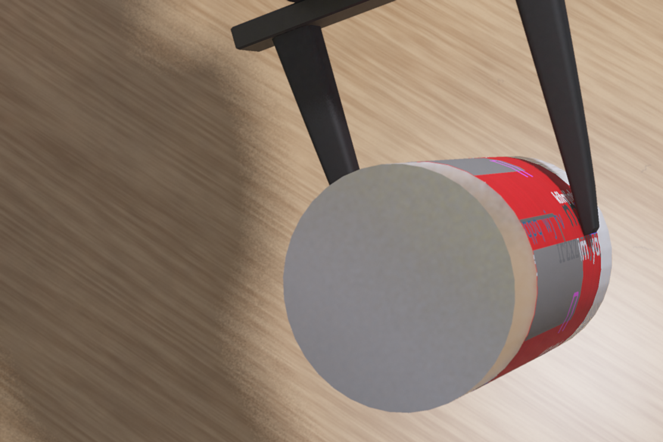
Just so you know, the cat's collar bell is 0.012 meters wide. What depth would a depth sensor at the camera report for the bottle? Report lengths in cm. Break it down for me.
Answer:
Real size ~ 4.9 cm
Edges: (440, 160), (455, 399)
Size in pixels = sqrt((455 - 440)**2 + (399 - 160)**2) = 239 px
Focal length ~ 1430 px
Distance = focal length * real size / size in pixels = 1430 * 4.9 / 239 = 29.3 cm
